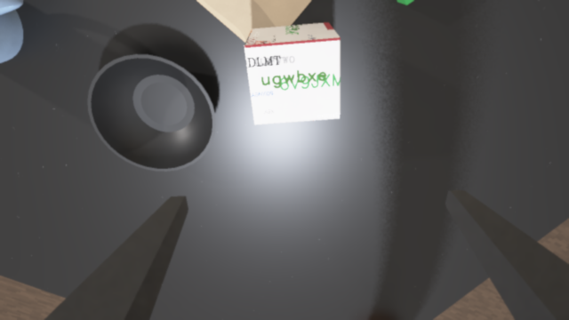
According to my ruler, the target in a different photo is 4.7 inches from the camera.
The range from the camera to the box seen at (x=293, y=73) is 10.5 inches.
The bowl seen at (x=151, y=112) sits 14.1 inches from the camera.
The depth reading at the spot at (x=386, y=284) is 19.6 inches.
